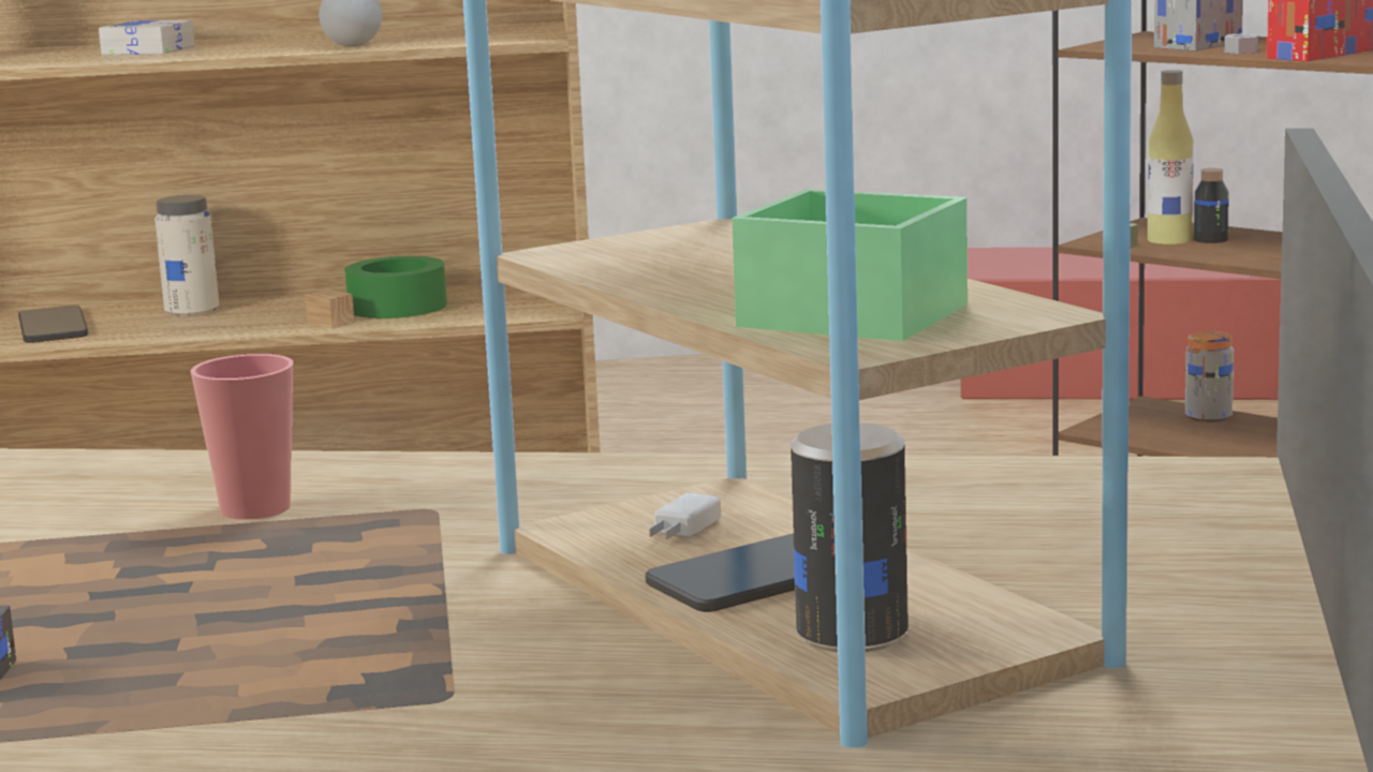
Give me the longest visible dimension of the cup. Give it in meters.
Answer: 0.12 meters
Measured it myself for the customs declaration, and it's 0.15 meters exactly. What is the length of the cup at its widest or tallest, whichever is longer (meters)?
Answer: 0.15 meters
